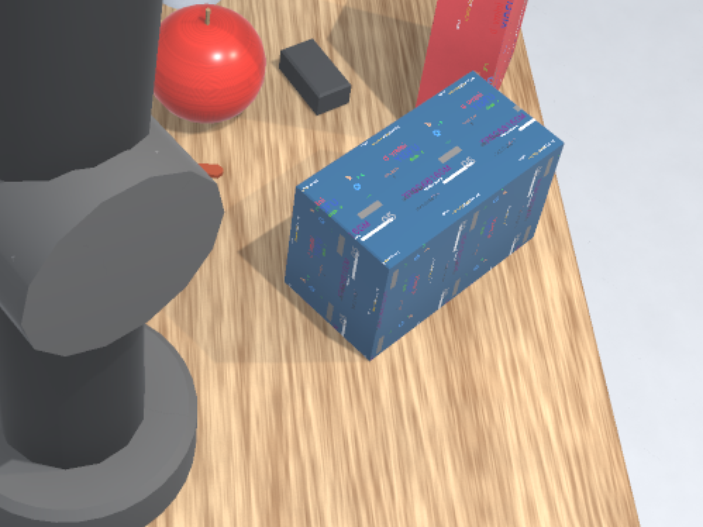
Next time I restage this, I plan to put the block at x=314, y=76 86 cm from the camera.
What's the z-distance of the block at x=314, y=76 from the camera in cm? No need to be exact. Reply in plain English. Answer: Approximately 84 cm.
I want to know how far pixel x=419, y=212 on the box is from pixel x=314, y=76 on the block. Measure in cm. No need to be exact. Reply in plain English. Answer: approx 16 cm
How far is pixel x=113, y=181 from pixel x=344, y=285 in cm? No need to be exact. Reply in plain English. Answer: About 24 cm apart.
